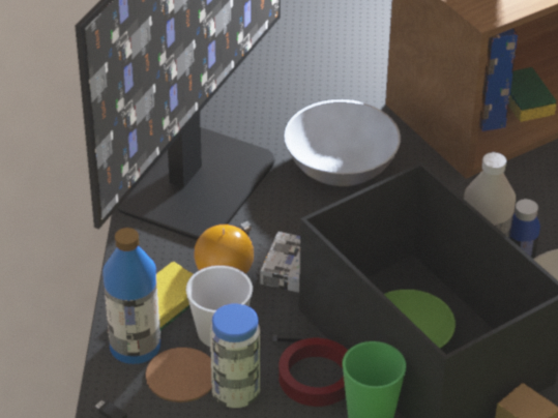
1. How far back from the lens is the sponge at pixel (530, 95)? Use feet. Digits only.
8.4
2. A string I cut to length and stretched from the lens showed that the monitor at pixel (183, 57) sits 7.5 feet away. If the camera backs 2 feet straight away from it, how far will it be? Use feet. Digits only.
9.5
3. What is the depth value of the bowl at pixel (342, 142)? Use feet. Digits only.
8.3
